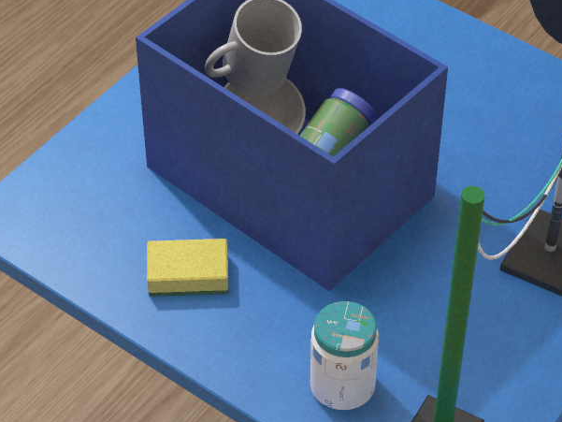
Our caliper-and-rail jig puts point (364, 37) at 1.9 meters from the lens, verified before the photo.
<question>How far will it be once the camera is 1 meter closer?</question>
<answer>0.9 meters</answer>
